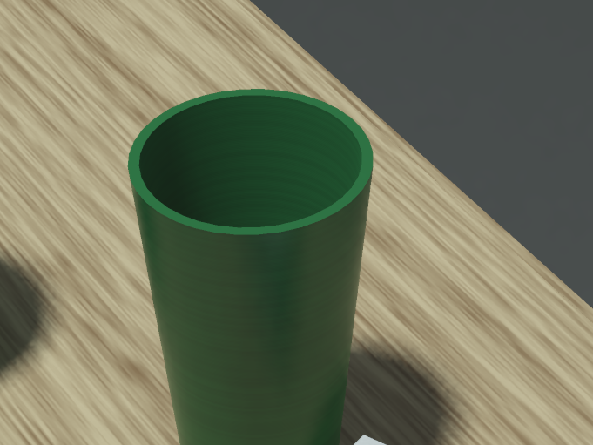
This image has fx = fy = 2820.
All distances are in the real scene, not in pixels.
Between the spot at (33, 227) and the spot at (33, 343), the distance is 2 inches.
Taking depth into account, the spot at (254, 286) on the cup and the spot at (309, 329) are 1 inch apart.
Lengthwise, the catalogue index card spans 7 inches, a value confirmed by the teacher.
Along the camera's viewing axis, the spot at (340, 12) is 131 inches out.
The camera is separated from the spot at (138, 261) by 34 inches.
